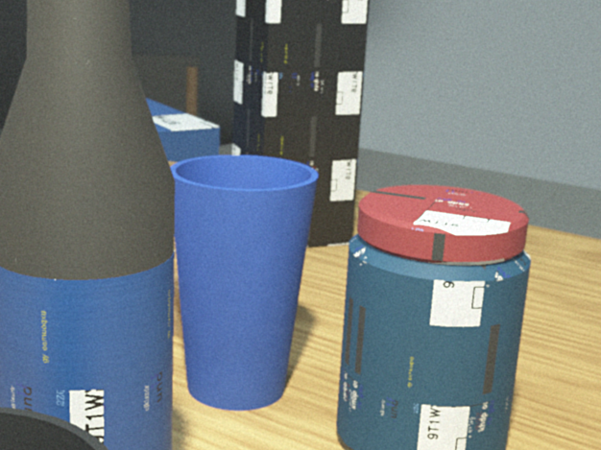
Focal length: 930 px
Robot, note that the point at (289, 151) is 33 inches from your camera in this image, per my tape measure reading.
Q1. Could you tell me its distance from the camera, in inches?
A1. 33 inches

